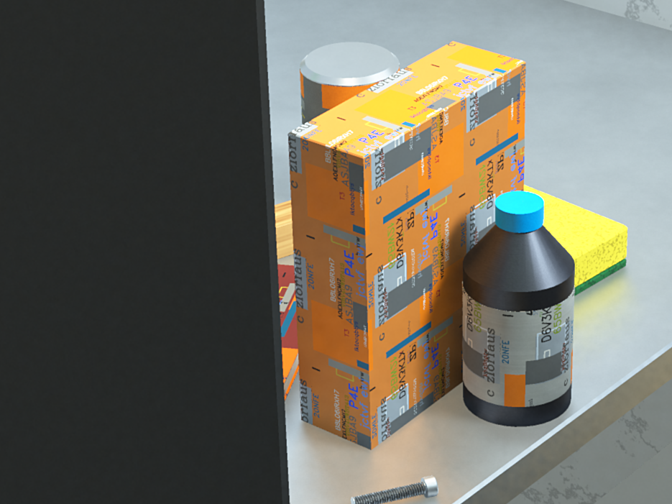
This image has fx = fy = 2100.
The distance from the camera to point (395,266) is 126 centimetres.
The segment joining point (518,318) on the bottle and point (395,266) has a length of 8 centimetres.
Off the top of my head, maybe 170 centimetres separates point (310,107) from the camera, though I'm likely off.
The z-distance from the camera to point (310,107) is 155 centimetres.
